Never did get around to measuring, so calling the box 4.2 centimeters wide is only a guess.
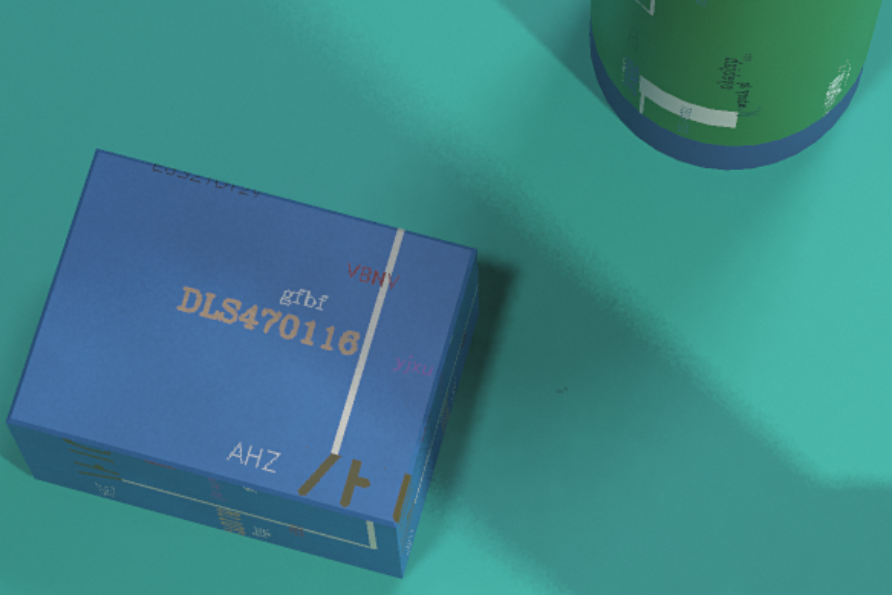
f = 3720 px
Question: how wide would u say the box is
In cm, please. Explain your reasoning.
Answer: Distance ≈ 66.7 cm
Edges: (45, 306), (449, 416)
Span in the image = √((449 - 45)² + (416 - 306)²) = 419 px
True span = distance × span in the image / focal length = 66.7 × 419 / 3720 = 7.5 cm
